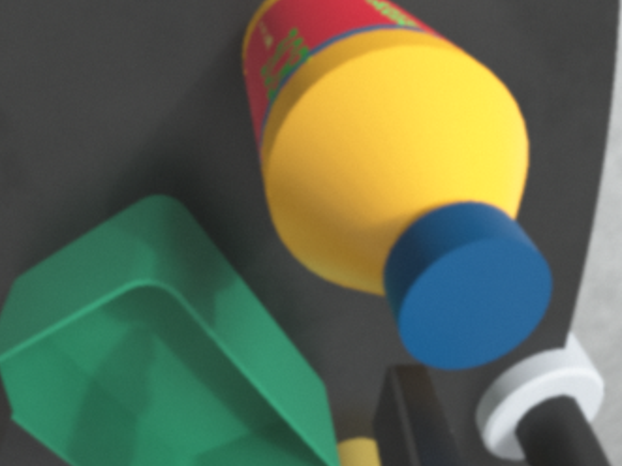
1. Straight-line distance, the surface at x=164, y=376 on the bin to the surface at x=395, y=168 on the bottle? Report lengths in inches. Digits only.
9.6
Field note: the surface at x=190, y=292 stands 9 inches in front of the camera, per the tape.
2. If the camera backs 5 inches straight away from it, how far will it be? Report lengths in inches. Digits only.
14
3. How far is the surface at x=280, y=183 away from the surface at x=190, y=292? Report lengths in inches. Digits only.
4.1
